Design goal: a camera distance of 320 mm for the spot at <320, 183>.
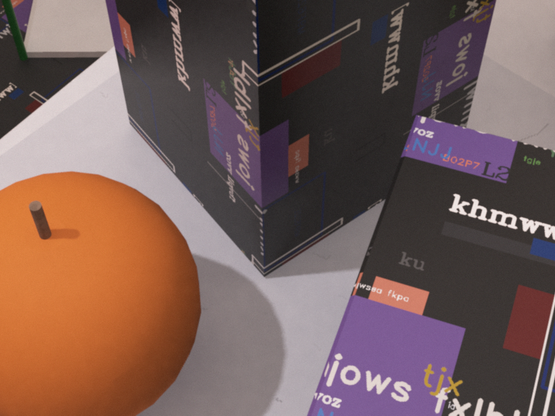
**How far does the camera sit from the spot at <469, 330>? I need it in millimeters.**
about 171 mm

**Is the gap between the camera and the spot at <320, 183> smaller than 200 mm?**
no

